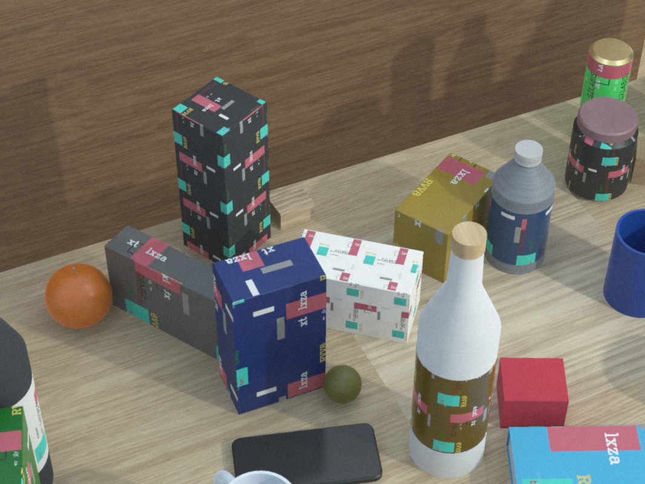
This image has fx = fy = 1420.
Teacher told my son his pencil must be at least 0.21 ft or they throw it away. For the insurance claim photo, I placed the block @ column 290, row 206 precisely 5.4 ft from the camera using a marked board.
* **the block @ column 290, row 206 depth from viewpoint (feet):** 5.4
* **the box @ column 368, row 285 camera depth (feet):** 4.9
